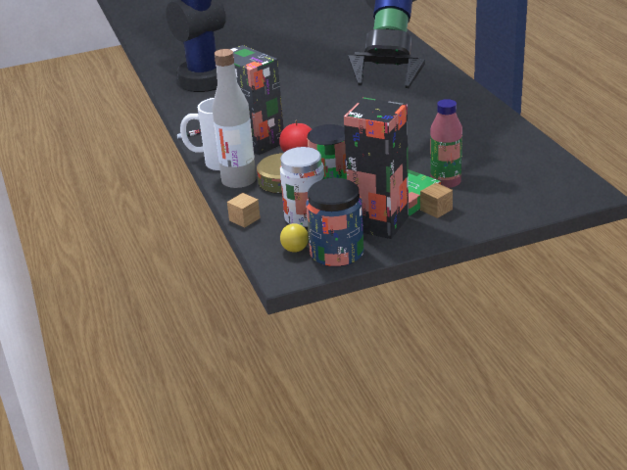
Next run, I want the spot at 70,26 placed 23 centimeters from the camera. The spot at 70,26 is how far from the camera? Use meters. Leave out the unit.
4.62
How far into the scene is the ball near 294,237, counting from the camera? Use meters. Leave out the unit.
1.43
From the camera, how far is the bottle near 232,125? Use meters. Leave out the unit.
1.57
